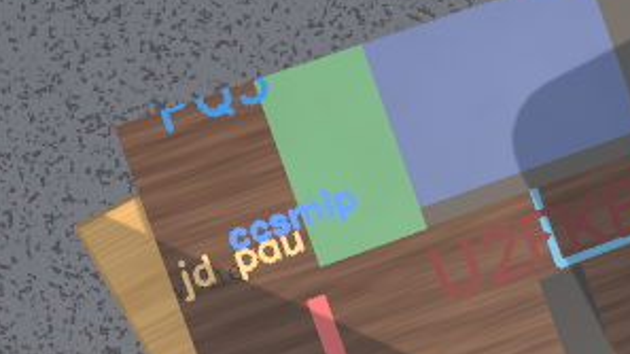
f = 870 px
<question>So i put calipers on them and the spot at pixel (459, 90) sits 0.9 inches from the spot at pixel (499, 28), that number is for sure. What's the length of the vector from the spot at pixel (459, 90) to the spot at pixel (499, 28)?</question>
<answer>0.9 inches.</answer>
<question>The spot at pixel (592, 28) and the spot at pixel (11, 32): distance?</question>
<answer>About 34.1 inches.</answer>
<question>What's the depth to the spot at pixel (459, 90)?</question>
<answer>About 10.3 inches.</answer>
